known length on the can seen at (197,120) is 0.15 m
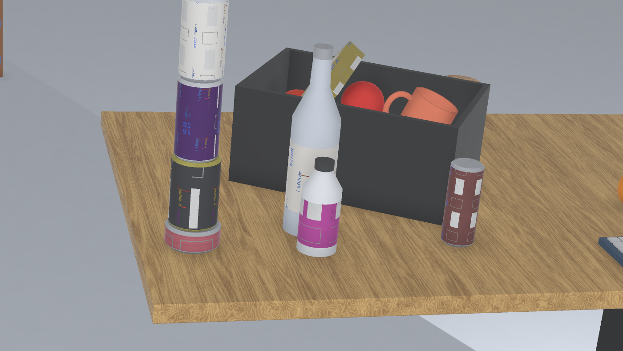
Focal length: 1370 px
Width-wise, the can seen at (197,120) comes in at 0.08 m.
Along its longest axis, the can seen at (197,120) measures 0.15 m.
